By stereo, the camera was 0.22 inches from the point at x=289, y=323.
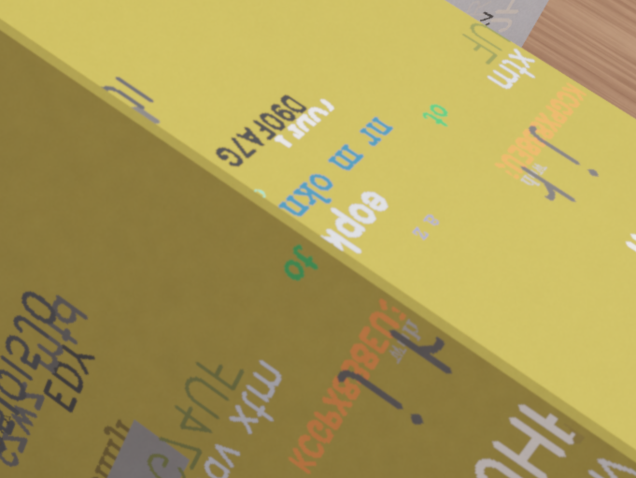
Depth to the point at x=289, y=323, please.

Roughly 6.9 inches. The 0.22 inches figure must have the wrong number or unit.

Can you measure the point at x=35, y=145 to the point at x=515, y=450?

2.7 inches

